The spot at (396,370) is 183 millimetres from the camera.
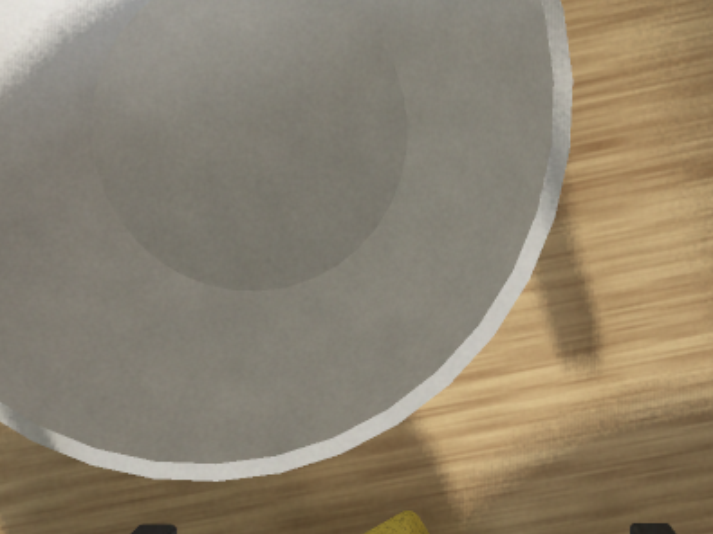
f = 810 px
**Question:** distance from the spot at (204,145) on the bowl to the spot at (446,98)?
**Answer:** 66 millimetres

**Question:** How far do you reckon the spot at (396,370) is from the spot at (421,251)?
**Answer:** 35 millimetres

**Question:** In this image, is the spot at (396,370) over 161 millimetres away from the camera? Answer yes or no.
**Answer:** yes

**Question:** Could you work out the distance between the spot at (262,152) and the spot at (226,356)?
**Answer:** 55 millimetres

